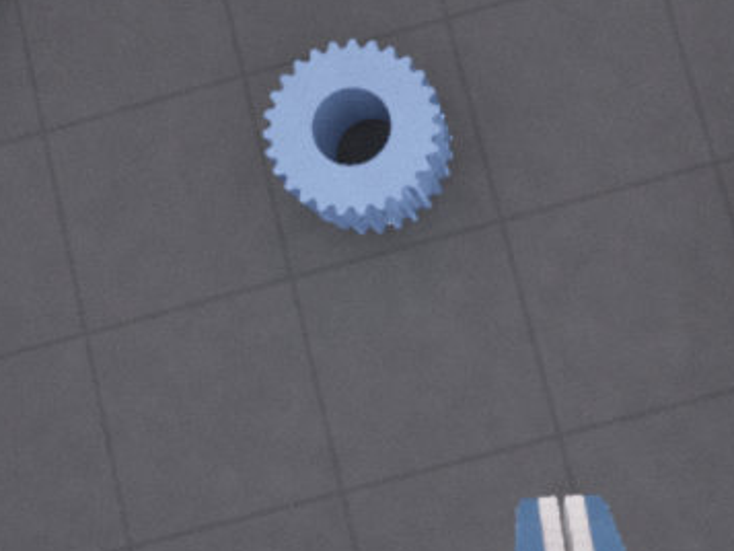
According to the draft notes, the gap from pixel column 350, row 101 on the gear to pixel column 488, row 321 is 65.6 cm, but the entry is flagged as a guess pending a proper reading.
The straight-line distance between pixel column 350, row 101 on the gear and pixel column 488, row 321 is 4.8 cm.
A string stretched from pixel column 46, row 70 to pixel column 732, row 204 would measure 13.9 cm.
